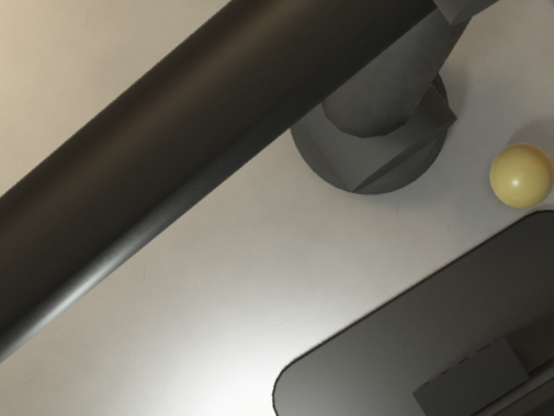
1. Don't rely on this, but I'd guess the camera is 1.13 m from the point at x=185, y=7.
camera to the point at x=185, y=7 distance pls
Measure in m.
1.65
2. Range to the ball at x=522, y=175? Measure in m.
1.59
